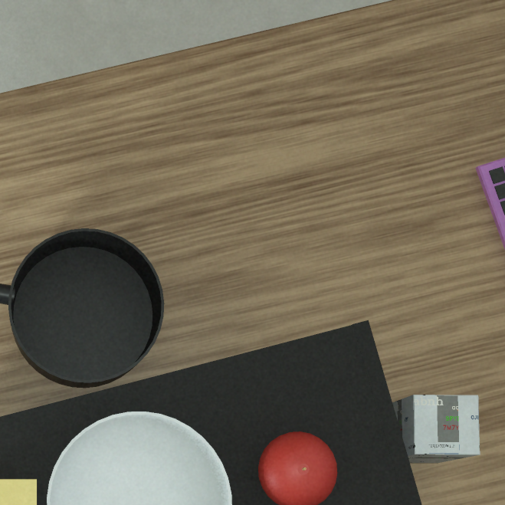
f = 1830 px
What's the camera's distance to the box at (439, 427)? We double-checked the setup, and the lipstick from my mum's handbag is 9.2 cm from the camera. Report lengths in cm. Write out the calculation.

Physical size ≈ 8.0 cm
Opposite edges: (400, 429), (478, 429)
Apparent size = 478 - 400 = 78 px
Distance = focal length · physical size / apparent size = 1830 · 8.0 / 78 = 187.7 cm
